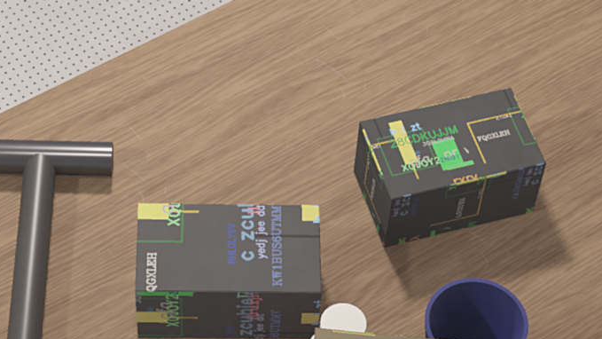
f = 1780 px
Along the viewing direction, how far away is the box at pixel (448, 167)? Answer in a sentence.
The z-distance from the camera to the box at pixel (448, 167) is 1.31 metres.
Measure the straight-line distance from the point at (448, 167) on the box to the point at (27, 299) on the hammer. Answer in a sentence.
In the real scene, the point at (448, 167) on the box and the point at (27, 299) on the hammer are separated by 0.32 metres, point to point.
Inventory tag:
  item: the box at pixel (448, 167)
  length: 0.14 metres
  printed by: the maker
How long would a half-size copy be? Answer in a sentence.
That comes to 0.07 metres.
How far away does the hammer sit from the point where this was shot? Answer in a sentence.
The hammer is at a depth of 1.29 metres.
